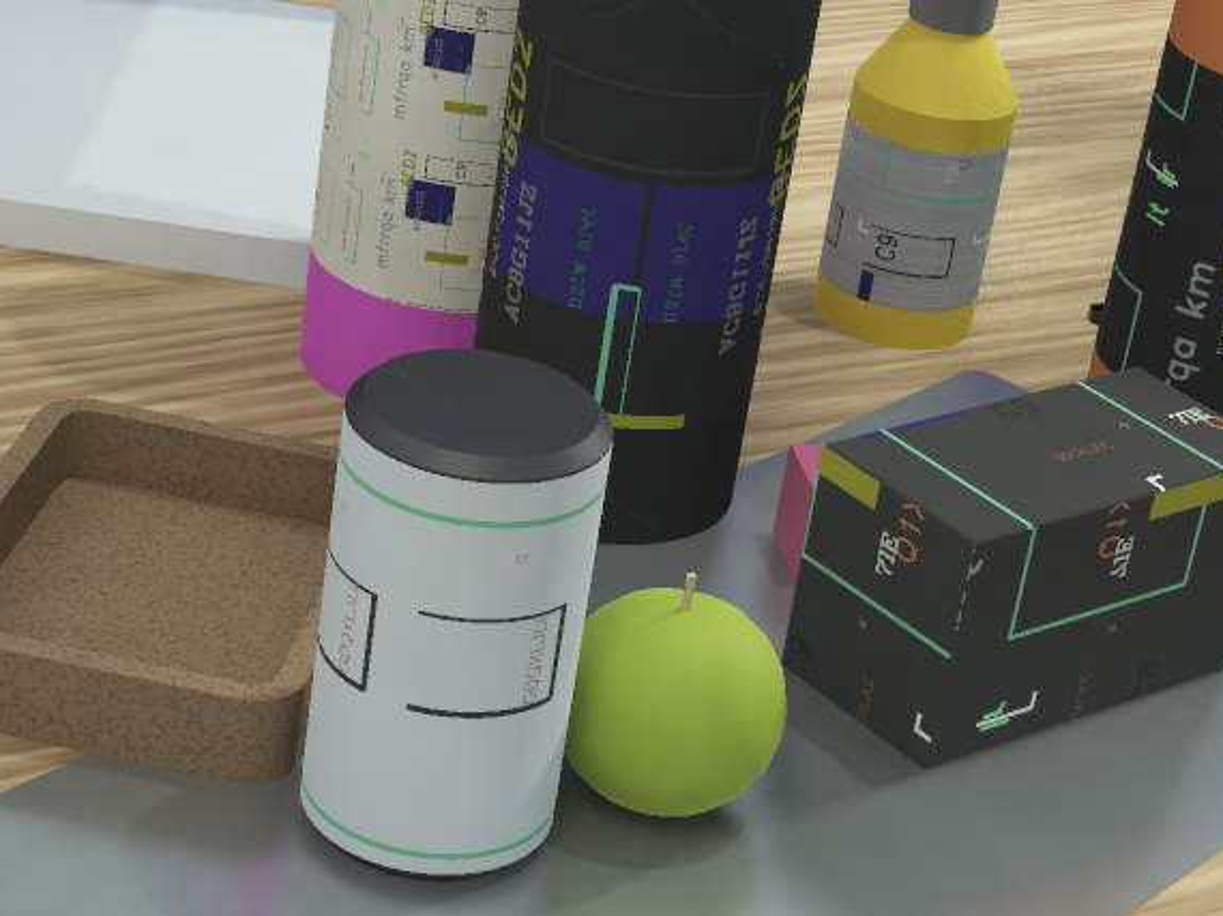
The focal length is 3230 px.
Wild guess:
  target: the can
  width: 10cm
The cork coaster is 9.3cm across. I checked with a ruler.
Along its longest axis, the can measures 13.3cm.
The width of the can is 6.4cm.
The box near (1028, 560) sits 88.2cm from the camera.
